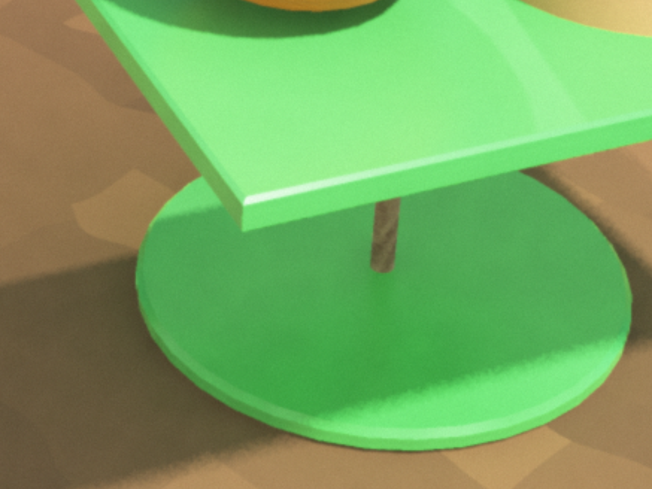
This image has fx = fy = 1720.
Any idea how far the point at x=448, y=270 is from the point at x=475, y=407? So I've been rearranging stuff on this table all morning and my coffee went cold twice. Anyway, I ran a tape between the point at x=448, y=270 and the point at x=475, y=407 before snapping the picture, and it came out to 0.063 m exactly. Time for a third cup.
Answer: 0.063 m
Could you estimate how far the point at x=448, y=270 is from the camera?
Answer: about 0.537 m
